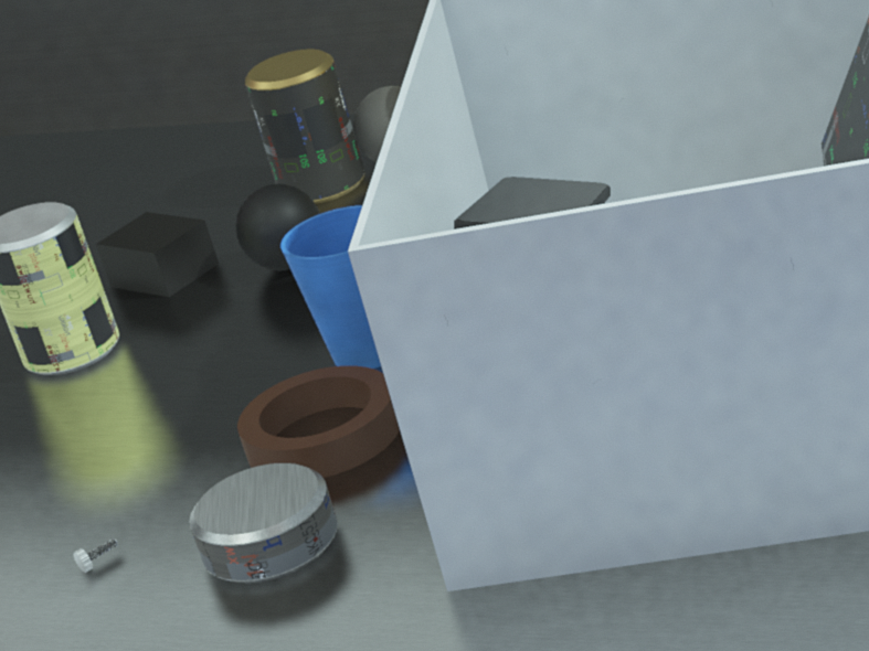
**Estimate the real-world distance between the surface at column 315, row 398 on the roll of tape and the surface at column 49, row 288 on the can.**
About 0.24 m.

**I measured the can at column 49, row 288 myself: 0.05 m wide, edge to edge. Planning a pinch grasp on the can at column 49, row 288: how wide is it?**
0.05 m.

